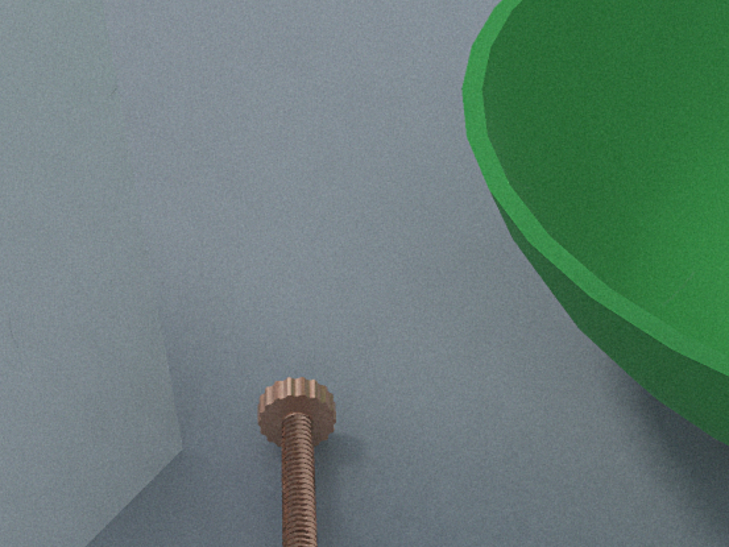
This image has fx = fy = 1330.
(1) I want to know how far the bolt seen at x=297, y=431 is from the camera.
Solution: ~19.7 centimetres
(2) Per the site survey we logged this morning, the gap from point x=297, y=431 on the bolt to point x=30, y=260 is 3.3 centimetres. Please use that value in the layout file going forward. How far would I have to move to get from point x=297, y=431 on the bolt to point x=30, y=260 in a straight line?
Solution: 3.3 centimetres
